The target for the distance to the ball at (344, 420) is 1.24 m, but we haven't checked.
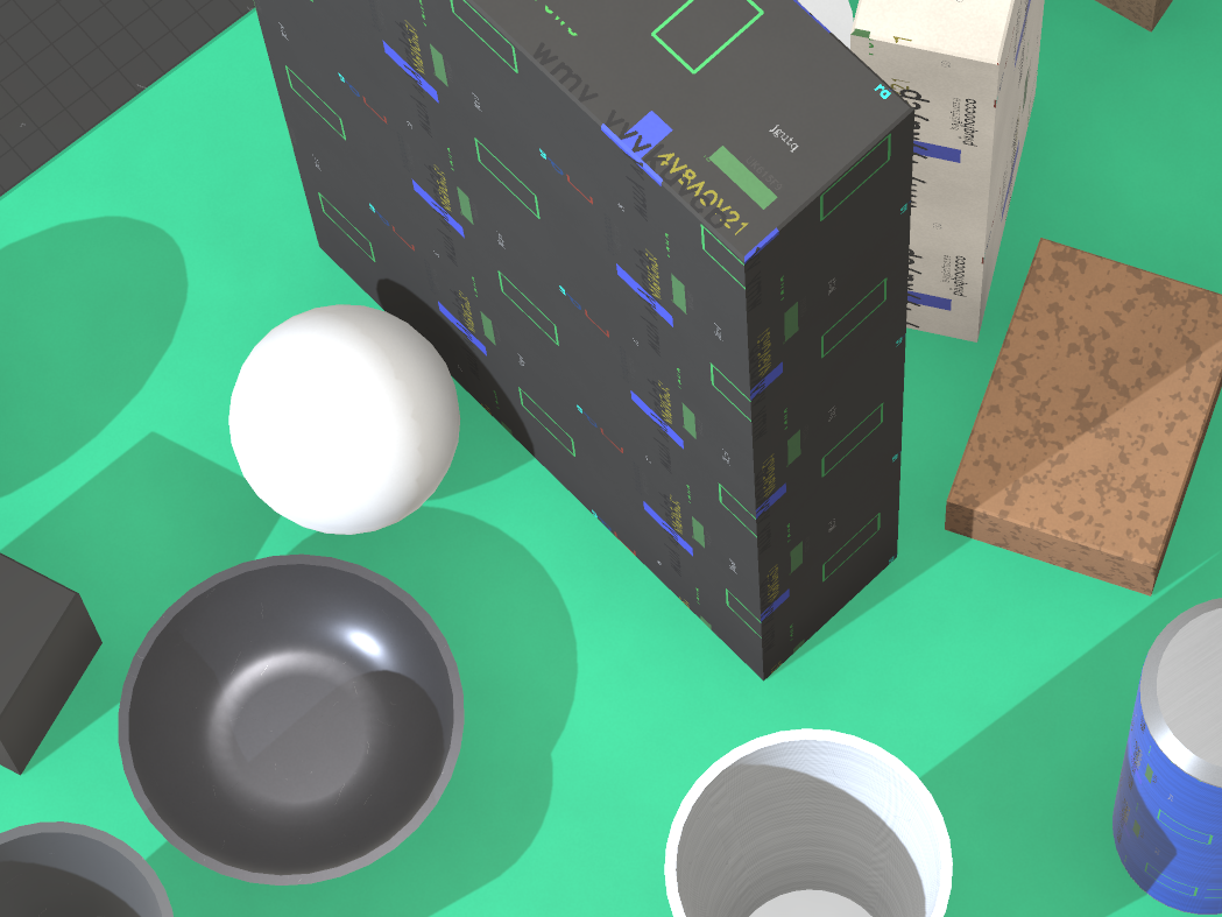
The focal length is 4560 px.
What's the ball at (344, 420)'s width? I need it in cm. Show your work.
Distance: about 130.9 cm
Edge pixels: (263, 338), (425, 500)
Apparent span = sqrt((425 - 263)^2 + (500 - 338)^2) = 229 px
Actual span = distance * apparent span / focal length = 130.9 * 229 / 4560 = 6.6 cm
